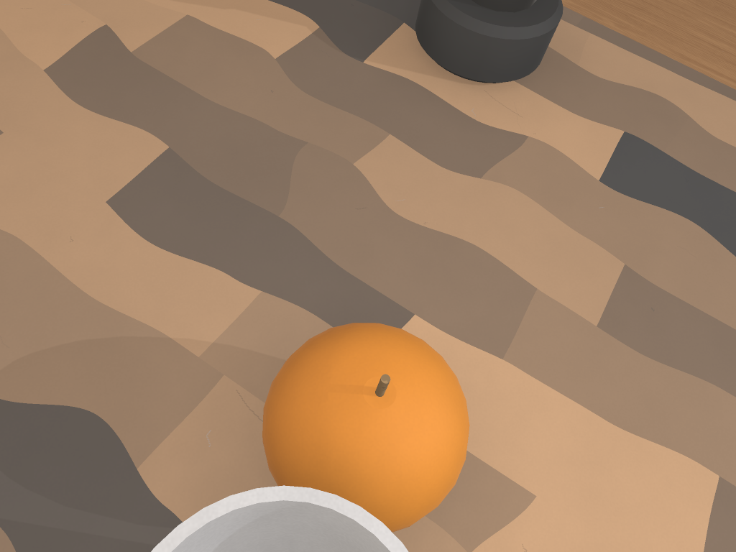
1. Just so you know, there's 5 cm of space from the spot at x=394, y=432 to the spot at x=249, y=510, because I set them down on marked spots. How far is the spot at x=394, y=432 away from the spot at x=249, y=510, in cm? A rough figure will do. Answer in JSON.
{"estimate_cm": 5}
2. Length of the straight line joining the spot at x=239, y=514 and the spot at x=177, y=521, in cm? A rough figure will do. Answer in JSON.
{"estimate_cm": 9}
